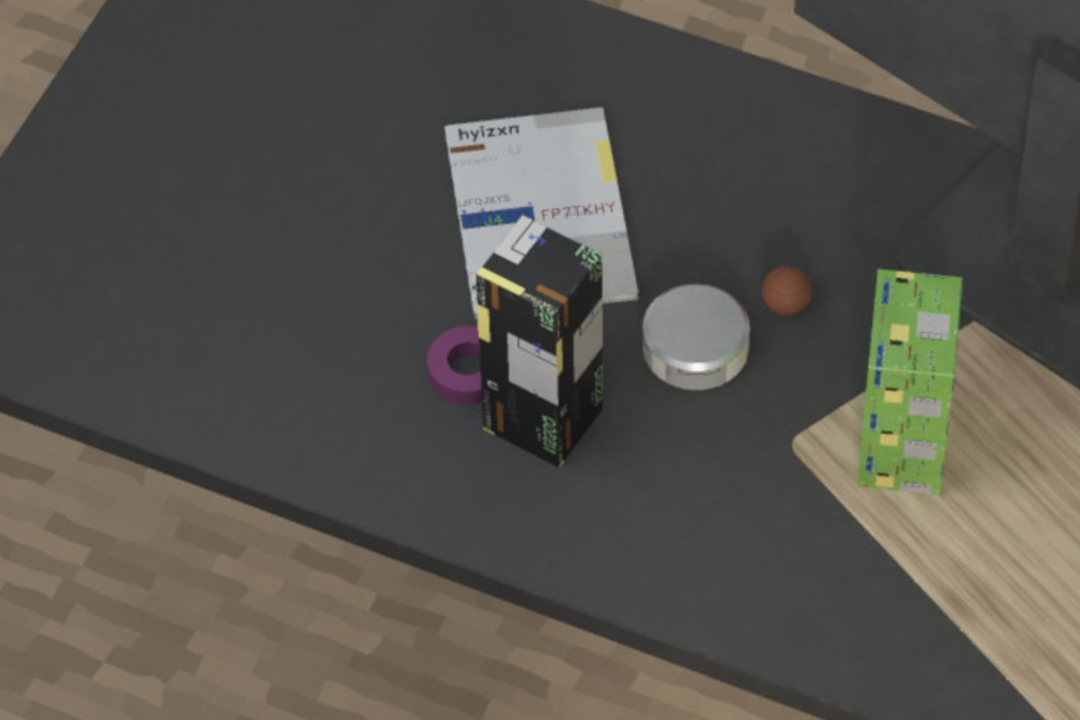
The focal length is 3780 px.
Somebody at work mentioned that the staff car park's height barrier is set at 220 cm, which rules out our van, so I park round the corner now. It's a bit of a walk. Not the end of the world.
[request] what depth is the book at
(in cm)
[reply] 312 cm.
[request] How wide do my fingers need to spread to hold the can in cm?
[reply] 8 cm.
